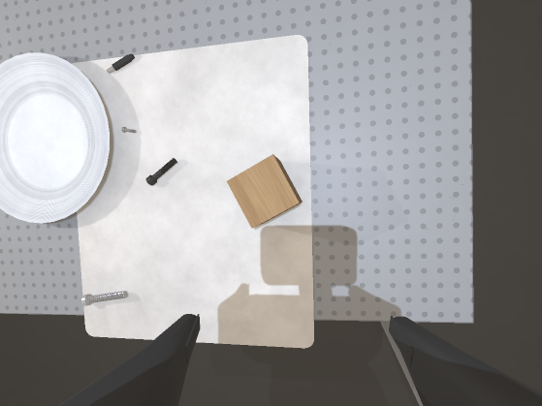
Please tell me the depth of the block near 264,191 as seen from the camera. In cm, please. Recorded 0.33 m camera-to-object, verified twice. 33
